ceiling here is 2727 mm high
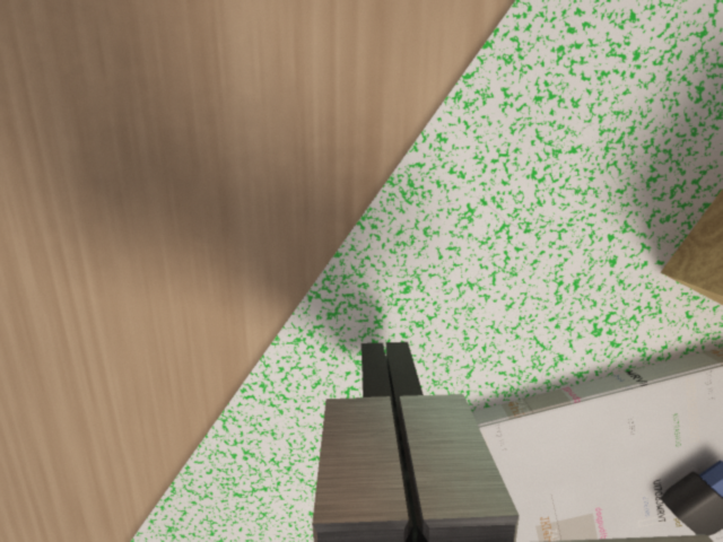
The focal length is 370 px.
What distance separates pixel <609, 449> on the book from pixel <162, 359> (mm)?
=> 209
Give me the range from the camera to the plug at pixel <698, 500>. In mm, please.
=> 163
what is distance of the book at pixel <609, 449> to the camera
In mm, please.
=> 170
